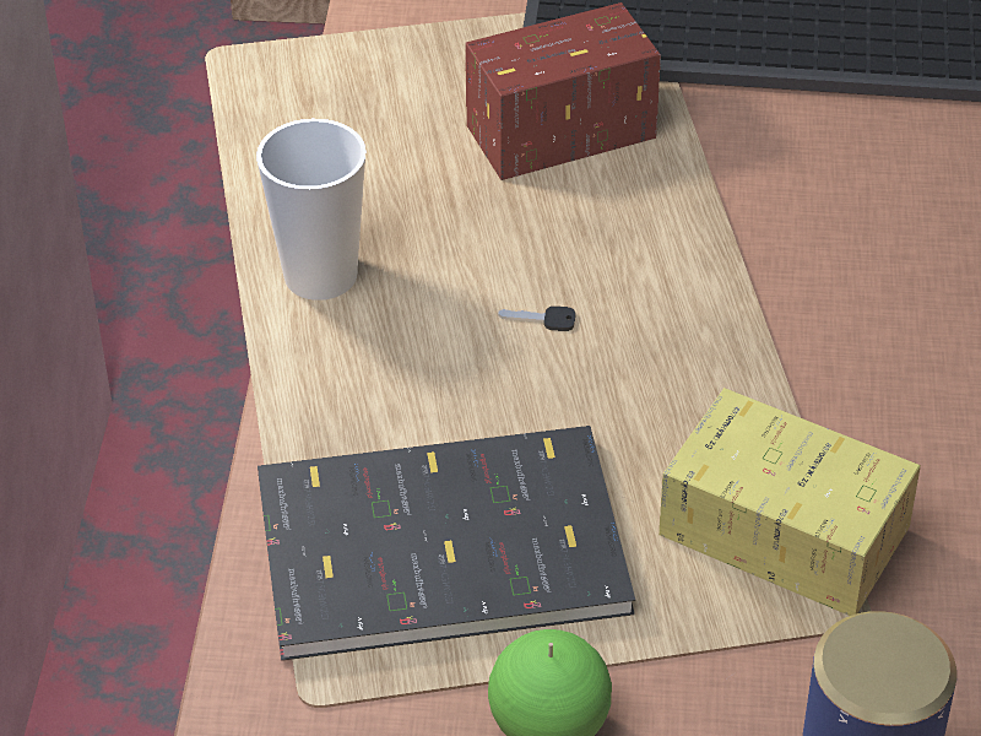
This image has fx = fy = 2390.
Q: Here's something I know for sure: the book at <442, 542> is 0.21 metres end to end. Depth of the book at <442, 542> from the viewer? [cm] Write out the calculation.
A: Physical size ≈ 21.0 cm, as given
Endpoints: (270, 563), (613, 520)
Size in the image = √((613 − 270)² + (563 − 520)²) = 346 px
Depth = focal length × physical size ÷ size in the image = 2390 × 21.0 ÷ 346 = 145.1 cm
